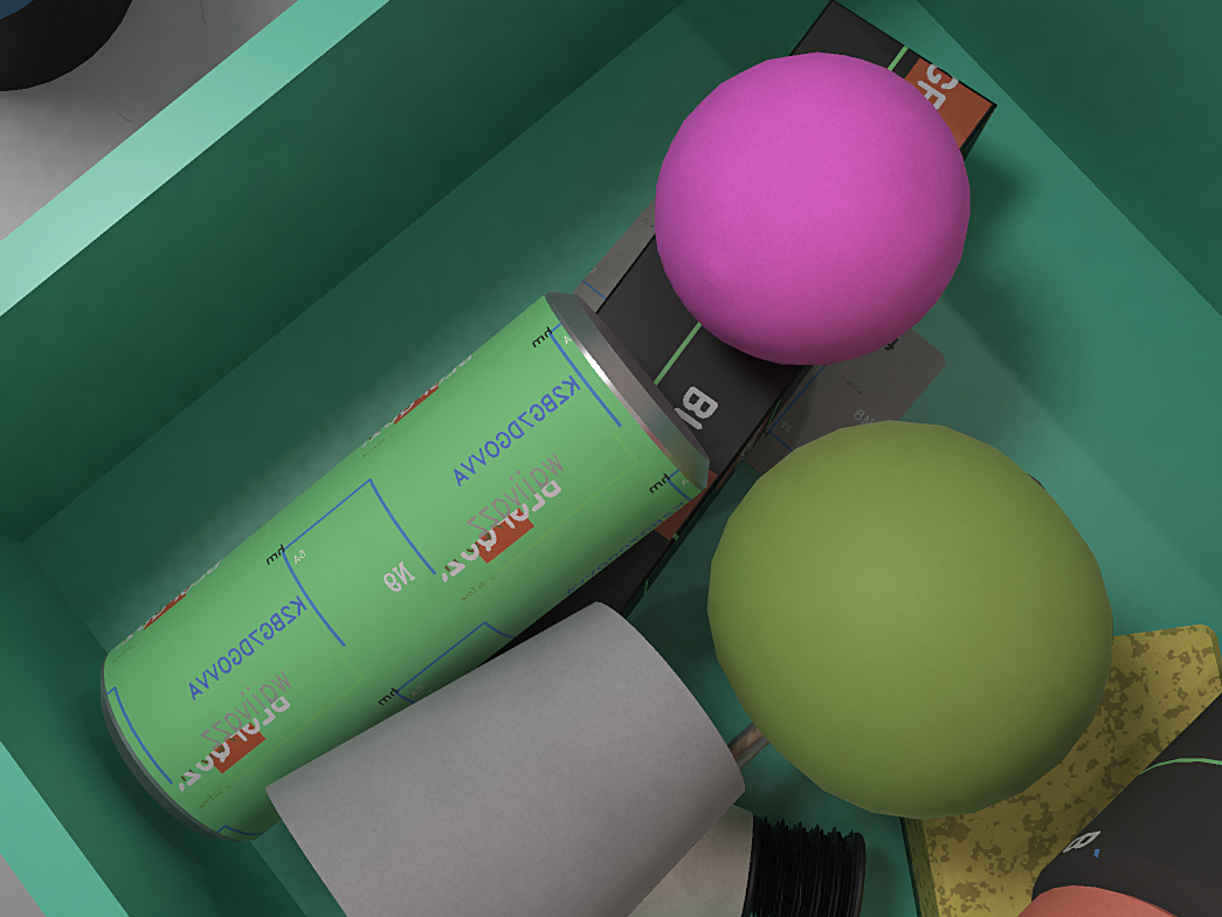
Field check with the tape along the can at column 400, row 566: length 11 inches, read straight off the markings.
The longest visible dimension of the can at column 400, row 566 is 11 inches.
